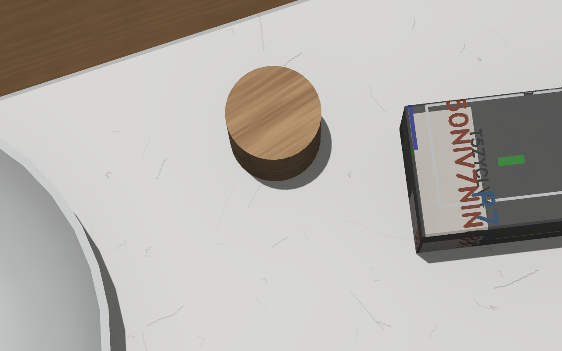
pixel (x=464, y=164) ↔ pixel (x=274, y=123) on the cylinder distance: 6.6 centimeters
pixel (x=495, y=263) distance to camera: 61.4 centimeters
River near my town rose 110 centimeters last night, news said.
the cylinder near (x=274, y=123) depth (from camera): 58.6 centimeters
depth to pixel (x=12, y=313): 60.8 centimeters
